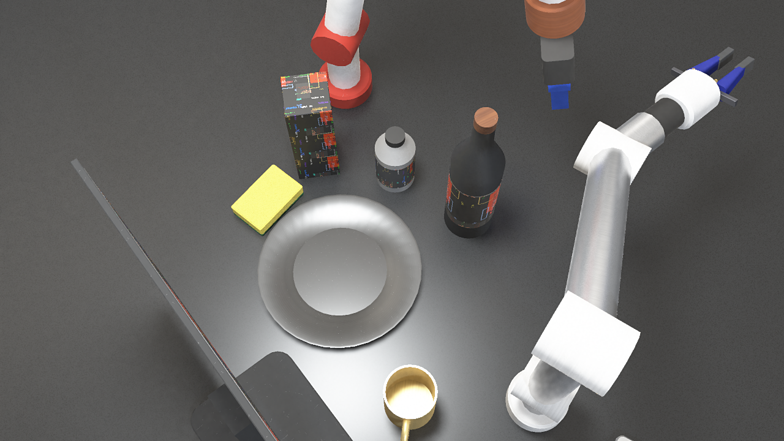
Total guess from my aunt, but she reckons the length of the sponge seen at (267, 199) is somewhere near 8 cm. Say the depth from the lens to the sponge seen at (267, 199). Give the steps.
Real size ~ 10.2 cm
Edges: (245, 222), (290, 176)
Apparent size = sqrt((290 - 245)**2 + (222 - 176)**2) = 64 px
Focal length ~ 830 px
Depth = focal length * real size / apparent size = 830 * 10.2 / 64 = 132.3 cm
